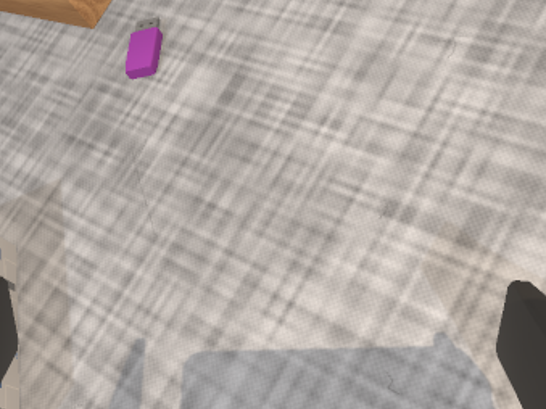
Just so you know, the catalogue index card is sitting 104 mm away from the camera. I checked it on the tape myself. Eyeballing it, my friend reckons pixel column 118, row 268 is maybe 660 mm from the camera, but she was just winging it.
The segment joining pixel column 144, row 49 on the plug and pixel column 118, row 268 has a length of 127 mm.
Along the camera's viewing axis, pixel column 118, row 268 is 324 mm out.
